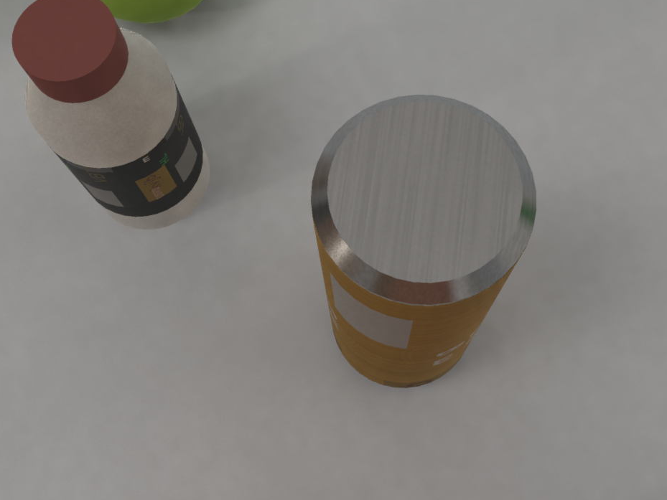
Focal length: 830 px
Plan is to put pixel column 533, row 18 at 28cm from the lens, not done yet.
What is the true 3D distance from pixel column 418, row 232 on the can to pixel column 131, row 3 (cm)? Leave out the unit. 19.2
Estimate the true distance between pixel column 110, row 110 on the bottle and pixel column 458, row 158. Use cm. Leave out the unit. 11.8
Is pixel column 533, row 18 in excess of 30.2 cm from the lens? Yep.
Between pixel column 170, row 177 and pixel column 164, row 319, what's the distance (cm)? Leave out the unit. 5.7
